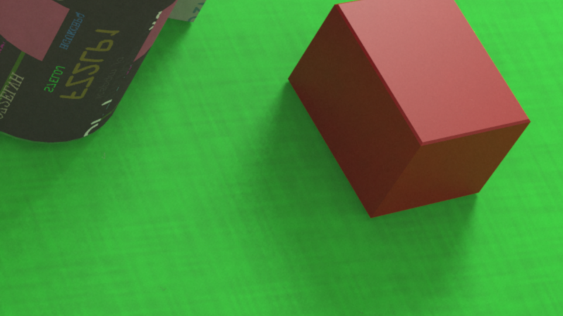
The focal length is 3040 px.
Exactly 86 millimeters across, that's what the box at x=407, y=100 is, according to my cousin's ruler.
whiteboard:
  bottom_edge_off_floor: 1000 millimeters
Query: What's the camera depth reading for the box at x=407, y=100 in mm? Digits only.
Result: 1372
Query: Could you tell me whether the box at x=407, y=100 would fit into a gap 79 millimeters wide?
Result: nope
